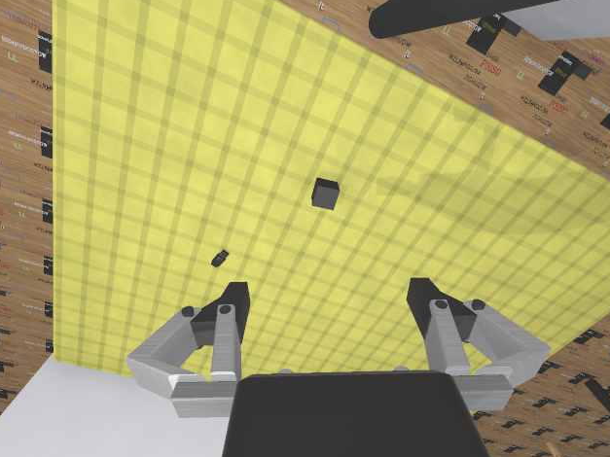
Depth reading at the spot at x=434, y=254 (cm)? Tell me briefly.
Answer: It's 48.5 cm away.
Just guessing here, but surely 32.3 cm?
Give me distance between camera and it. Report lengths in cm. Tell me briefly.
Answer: 48.5 cm from the camera.
